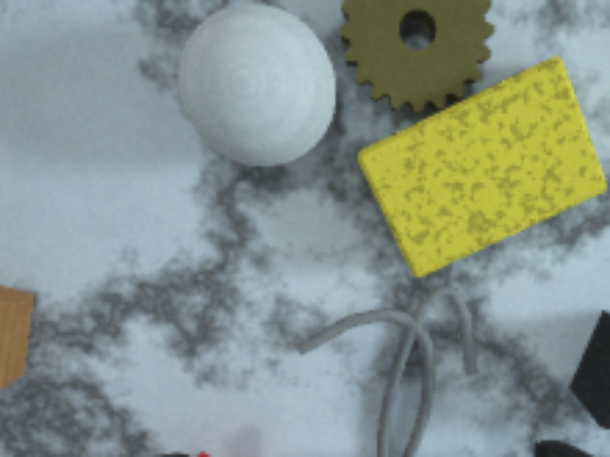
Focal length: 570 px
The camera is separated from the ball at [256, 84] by 20 cm.
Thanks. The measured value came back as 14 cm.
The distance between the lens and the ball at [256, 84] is 14 cm.
